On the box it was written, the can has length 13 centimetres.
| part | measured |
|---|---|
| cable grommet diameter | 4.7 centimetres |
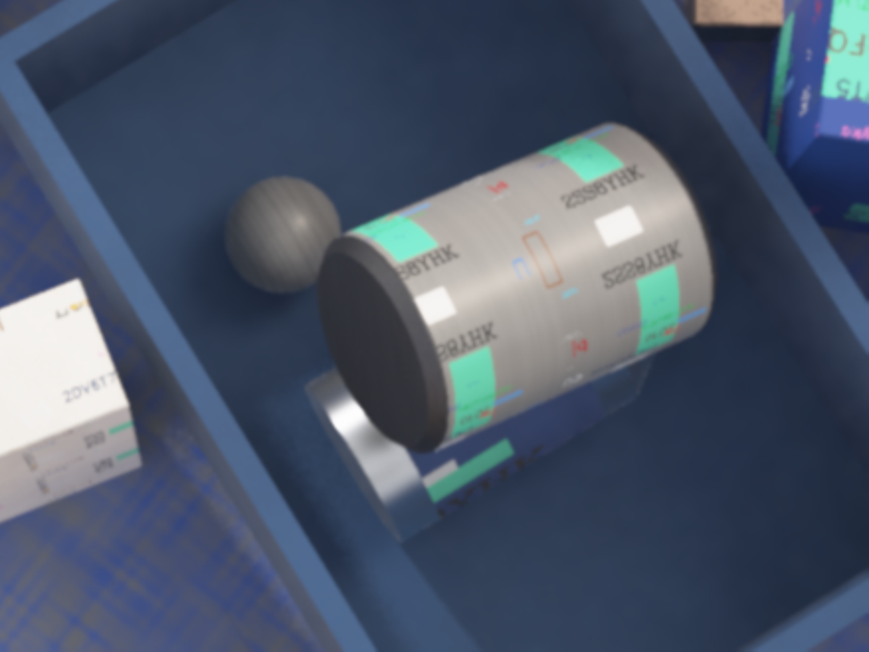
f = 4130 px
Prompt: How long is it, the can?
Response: 13 centimetres

